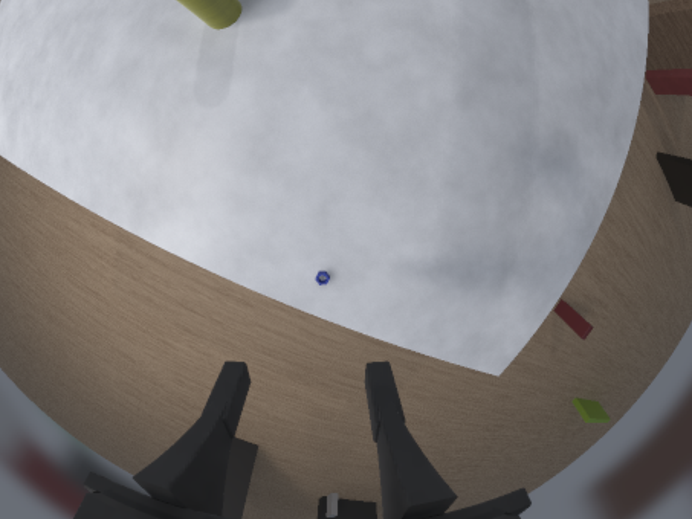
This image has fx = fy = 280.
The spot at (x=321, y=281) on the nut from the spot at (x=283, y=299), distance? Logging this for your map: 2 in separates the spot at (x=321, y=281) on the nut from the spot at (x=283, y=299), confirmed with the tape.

2 in, as you mentioned.

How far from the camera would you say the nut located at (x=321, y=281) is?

11.4 in.

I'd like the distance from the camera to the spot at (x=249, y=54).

The depth is 8 in.

